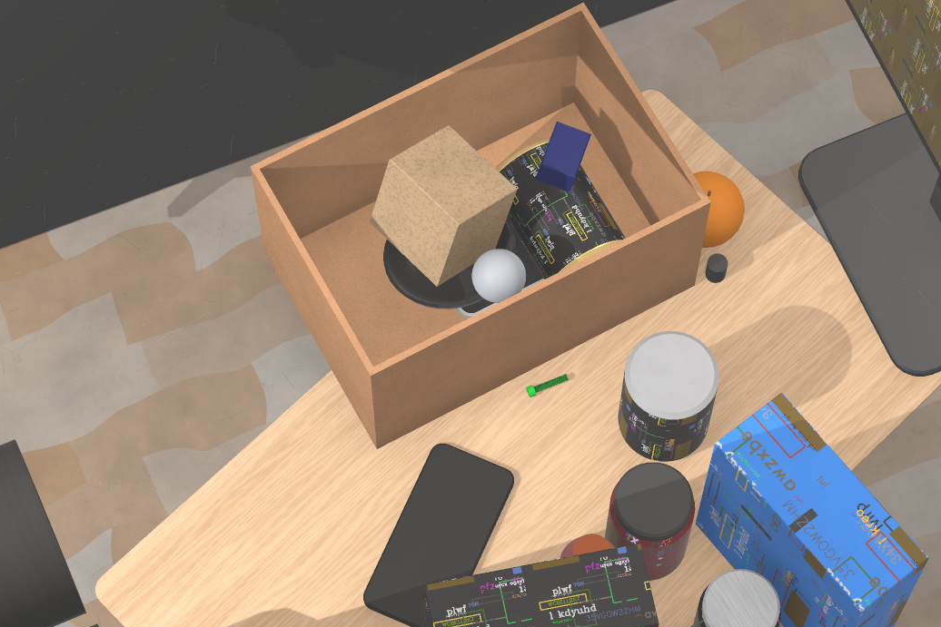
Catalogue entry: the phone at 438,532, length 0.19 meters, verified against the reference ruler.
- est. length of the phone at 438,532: 0.19 meters
